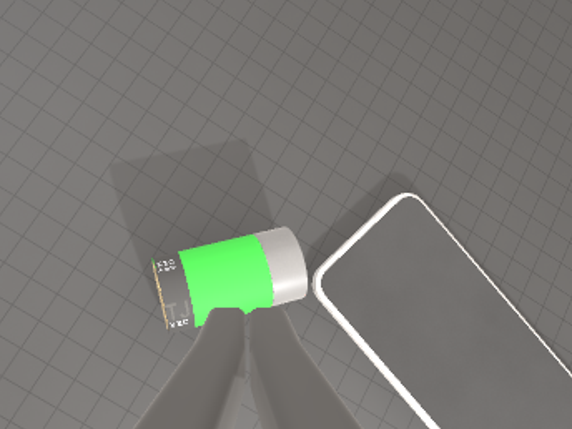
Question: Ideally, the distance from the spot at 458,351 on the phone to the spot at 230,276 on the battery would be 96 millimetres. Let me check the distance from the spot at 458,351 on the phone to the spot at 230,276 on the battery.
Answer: about 124 millimetres

